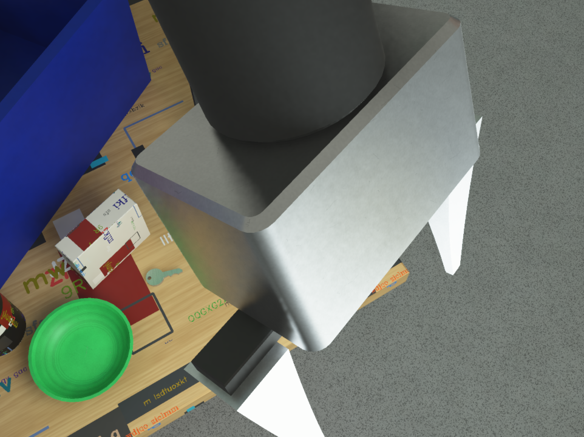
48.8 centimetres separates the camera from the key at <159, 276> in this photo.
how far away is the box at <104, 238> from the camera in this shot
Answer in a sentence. The camera depth at the box at <104, 238> is 45.5 centimetres.
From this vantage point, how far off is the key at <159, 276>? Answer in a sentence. The depth of the key at <159, 276> is 48.8 centimetres.
